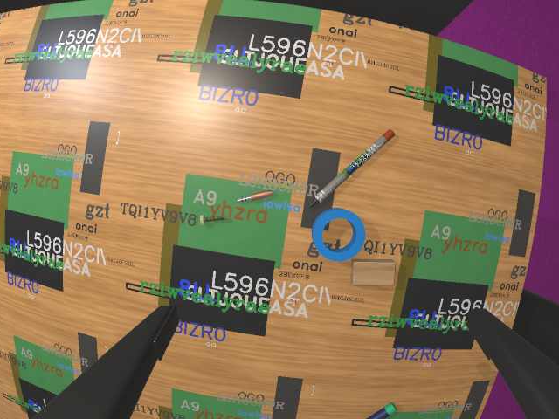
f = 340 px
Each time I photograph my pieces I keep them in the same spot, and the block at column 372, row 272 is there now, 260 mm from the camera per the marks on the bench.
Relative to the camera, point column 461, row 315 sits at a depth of 275 mm.
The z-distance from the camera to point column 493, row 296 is 273 mm.
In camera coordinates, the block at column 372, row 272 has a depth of 260 mm.
